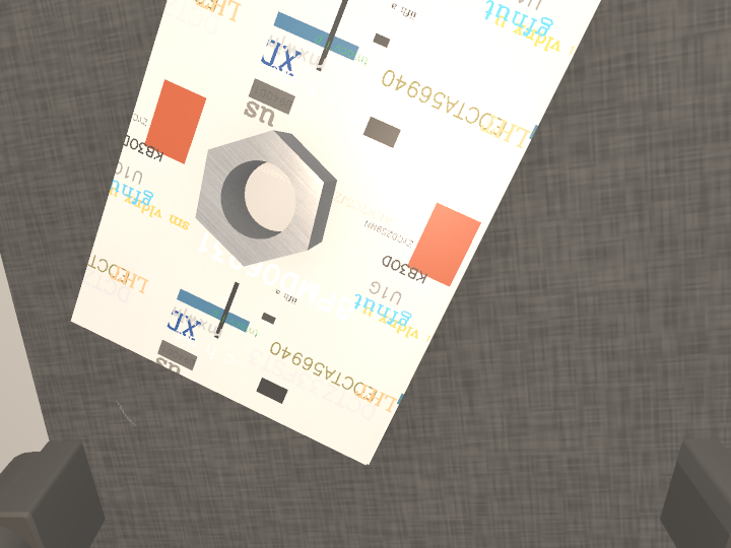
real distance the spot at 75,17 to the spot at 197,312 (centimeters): 12
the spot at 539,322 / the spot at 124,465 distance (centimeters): 19
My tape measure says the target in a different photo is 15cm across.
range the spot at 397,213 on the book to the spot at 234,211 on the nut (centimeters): 6
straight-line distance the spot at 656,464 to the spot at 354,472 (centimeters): 12
